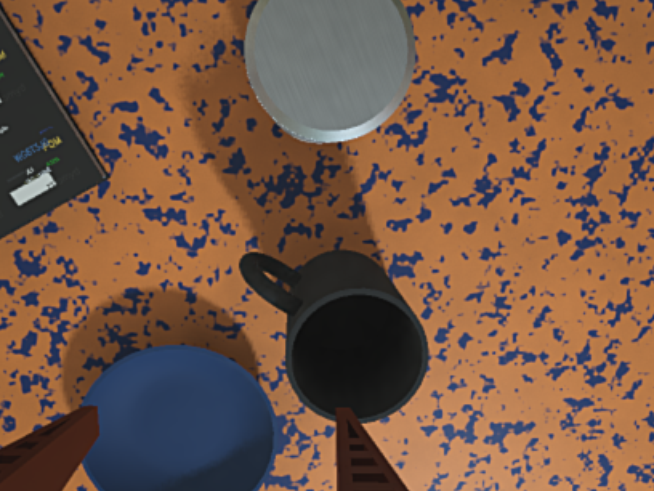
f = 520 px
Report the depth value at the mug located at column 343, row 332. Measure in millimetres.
345 millimetres
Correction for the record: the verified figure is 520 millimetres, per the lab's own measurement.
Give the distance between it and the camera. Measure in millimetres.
520 millimetres
